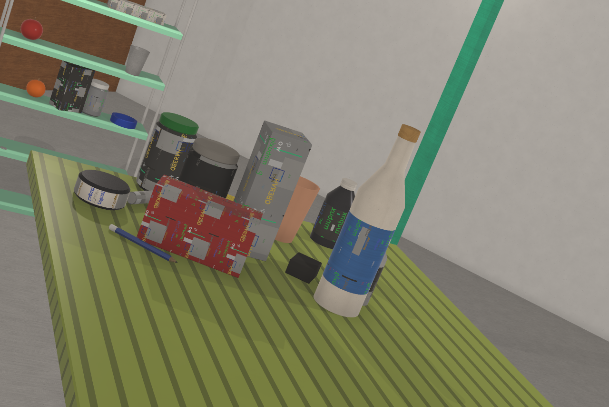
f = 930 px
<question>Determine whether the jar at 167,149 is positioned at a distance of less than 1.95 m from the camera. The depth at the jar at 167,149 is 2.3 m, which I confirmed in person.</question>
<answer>No.</answer>
